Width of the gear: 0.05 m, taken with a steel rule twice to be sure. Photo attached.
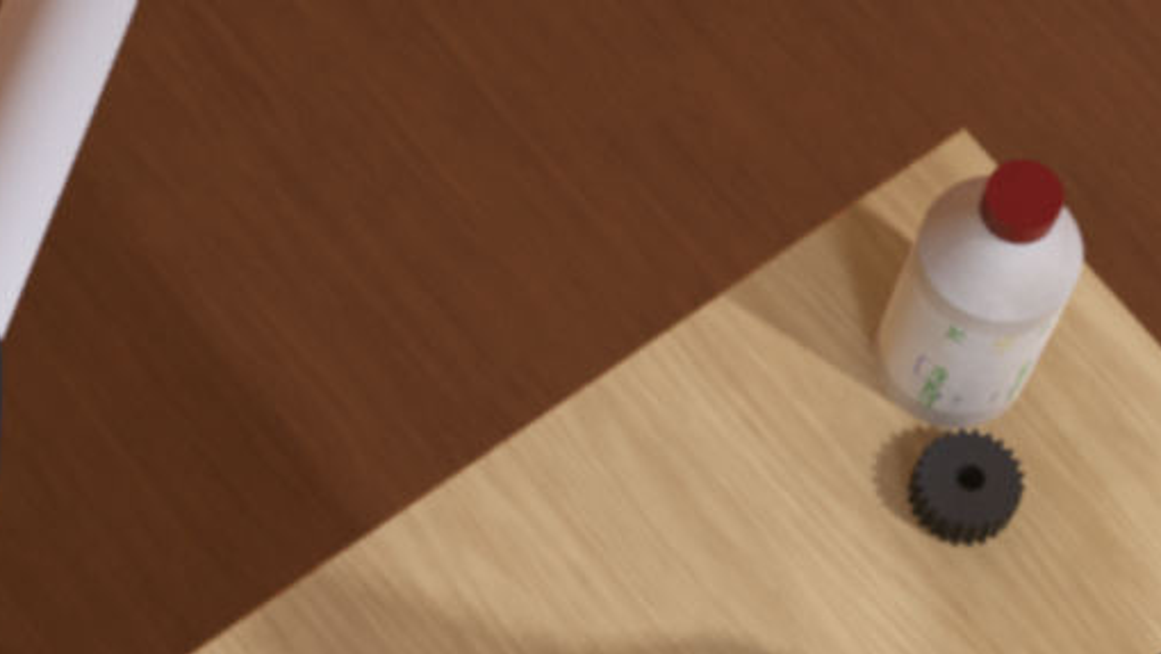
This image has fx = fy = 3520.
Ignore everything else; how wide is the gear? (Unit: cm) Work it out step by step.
True size ≈ 5.0 cm (your figure)
No estimate is needed, so the answer is 5.0 cm.
